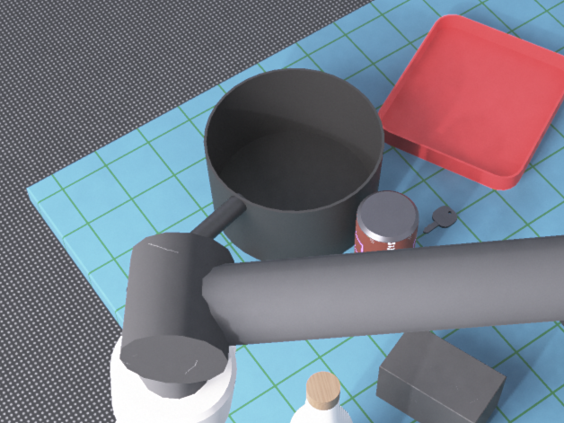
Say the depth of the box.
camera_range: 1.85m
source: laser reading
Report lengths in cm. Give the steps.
Distance ≈ 185.0 cm (from the question)
No estimate is needed, so the answer is 185.0 cm.
